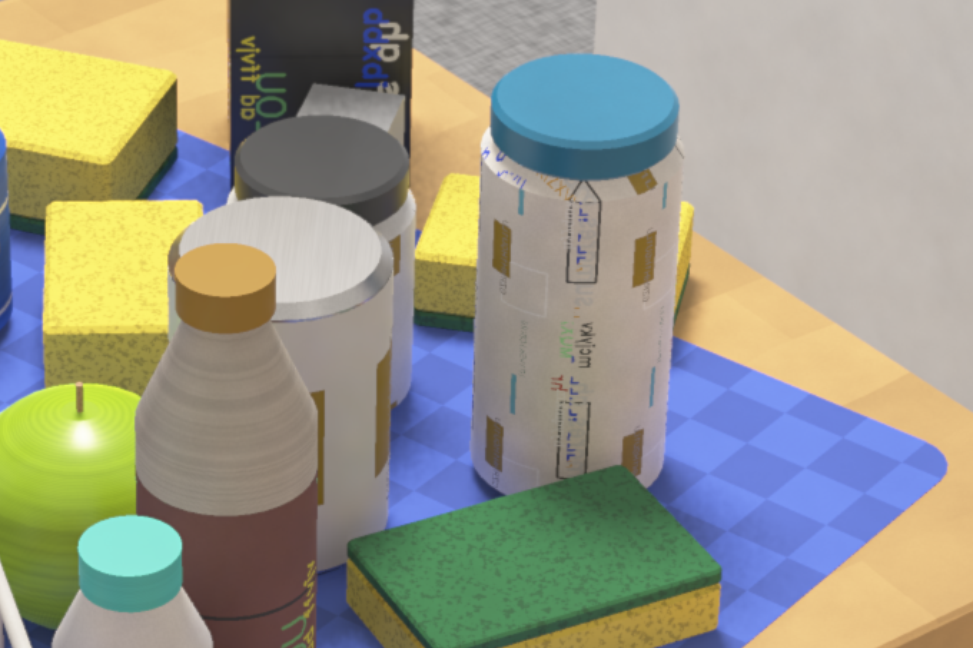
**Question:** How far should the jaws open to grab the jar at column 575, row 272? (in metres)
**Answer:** 0.07 m

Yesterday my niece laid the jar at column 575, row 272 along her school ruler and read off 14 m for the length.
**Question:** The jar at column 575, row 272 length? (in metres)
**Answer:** Roughly 0.14 m. The 14 m figure must have the wrong number or unit.

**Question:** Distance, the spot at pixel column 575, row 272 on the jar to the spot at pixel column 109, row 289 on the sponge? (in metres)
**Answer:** 0.19 m

